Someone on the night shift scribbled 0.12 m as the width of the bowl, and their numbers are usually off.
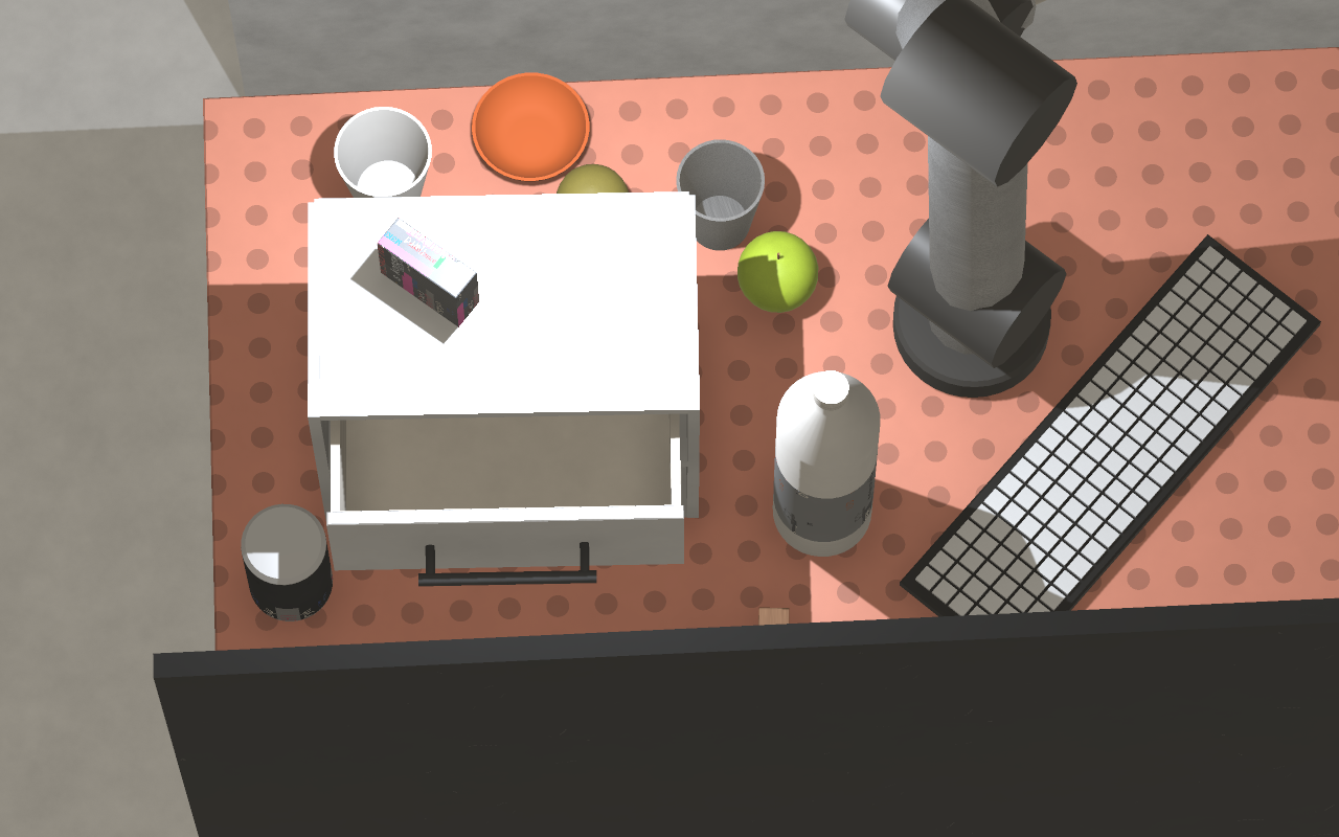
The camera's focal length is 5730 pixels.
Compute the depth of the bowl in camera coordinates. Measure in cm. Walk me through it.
Real size ≈ 10.5 cm
Edges: (472, 126), (588, 126)
Apparent size = 588 - 472 = 116 px
Depth = focal length * real size / apparent size = 5730 * 10.5 / 116 = 518.7 cm
